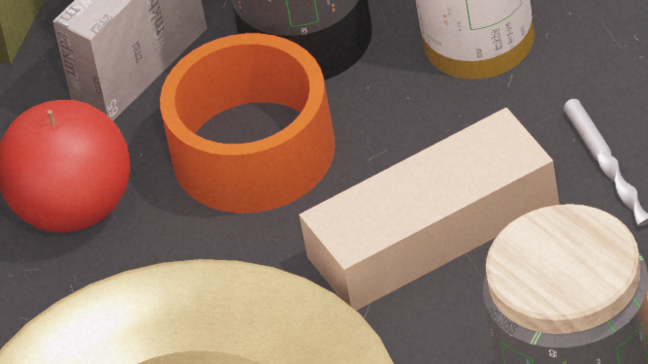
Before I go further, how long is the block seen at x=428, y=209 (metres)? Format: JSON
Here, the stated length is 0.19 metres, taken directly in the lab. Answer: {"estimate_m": 0.19}
